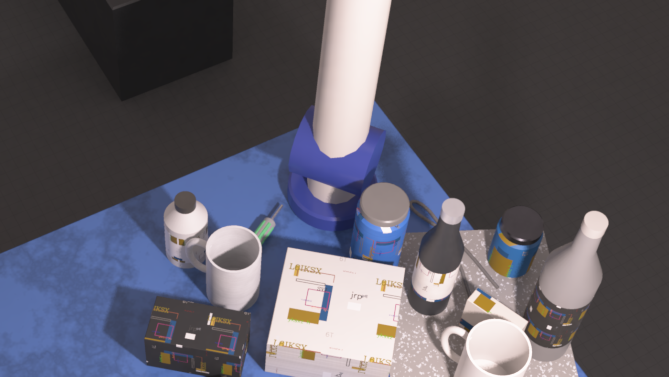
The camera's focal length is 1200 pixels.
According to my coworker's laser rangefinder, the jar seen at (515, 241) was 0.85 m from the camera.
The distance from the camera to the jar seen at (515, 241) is 0.85 m.
